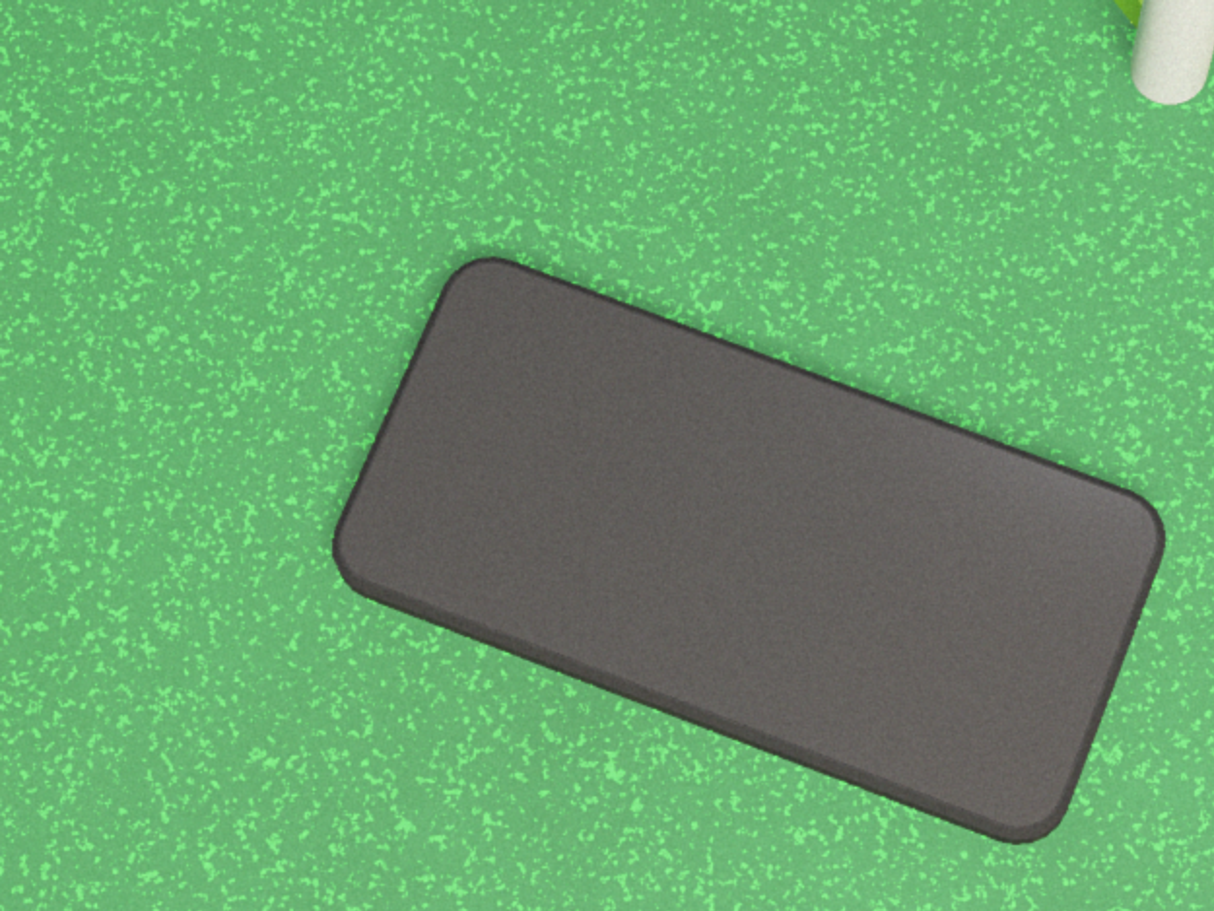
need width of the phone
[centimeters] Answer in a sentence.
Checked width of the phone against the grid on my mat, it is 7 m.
I think there's been a mix-up: it looks like 7 centimetres, not 7 m.
